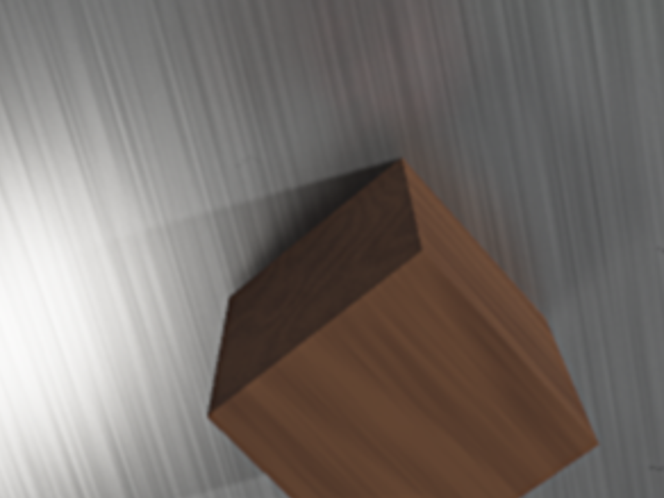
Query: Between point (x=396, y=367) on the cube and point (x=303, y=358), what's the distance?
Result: The direct distance between point (x=396, y=367) on the cube and point (x=303, y=358) works out to 0.5in.
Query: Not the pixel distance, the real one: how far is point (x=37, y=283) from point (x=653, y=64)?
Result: A straight line from point (x=37, y=283) to point (x=653, y=64) would be 4.1in long.
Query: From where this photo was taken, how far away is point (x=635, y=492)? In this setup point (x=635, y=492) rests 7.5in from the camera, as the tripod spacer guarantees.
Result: Point (x=635, y=492) has a depth from the camera of 7.5in.
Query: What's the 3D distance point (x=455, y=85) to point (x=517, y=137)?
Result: Taking depth into account, point (x=455, y=85) and point (x=517, y=137) are 0.5in apart.
